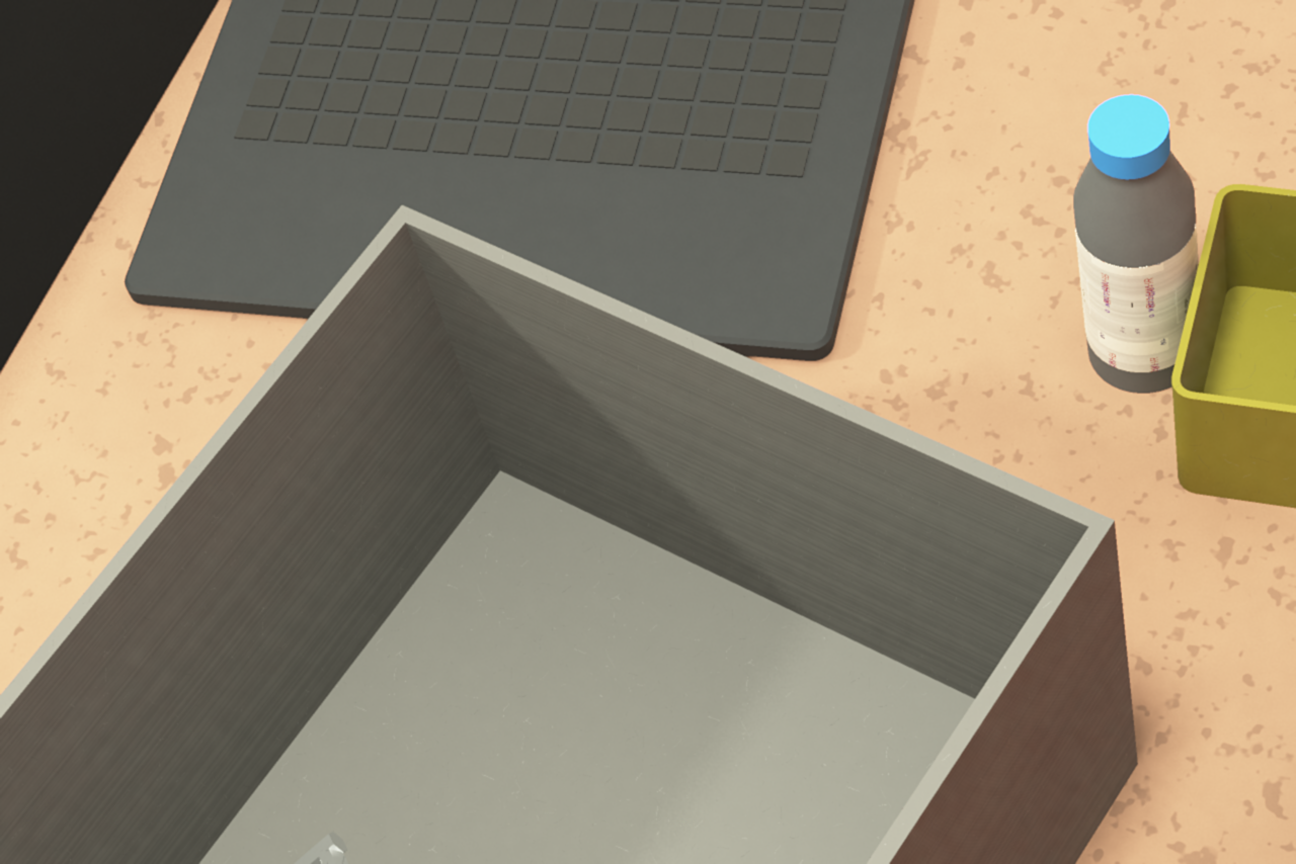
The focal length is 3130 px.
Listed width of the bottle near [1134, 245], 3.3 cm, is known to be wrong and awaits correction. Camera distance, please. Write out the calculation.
Real size ≈ 4.5 cm
Edges: (1078, 248), (1197, 240)
Size in pixels = √((1197 − 1078)² + (248 − 240)²) = 119 px
Depth = focal length × real size / size in pixels = 3130 × 4.5 / 119 = 118.4 cm
